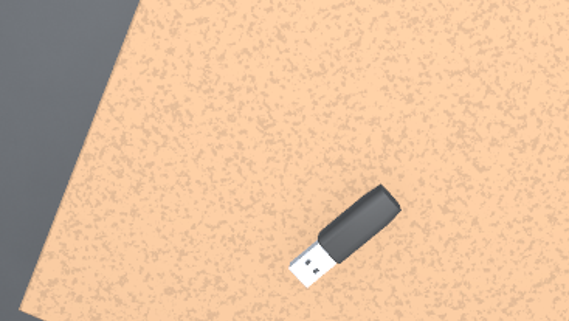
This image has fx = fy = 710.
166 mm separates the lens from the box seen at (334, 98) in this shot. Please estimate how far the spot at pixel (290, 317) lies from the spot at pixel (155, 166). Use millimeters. Straight line: 50 mm.
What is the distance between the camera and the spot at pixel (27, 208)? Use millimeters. 206 mm from the camera.
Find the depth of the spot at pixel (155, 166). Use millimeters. The camera is 173 mm from the spot at pixel (155, 166).
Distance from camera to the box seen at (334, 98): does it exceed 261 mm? Nope.
